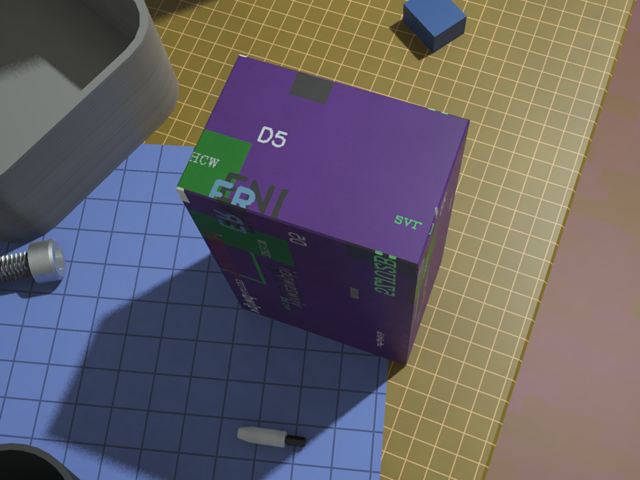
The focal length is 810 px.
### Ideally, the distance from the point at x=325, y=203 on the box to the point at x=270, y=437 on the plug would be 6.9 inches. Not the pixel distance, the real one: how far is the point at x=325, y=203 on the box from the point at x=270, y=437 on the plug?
6.8 inches.

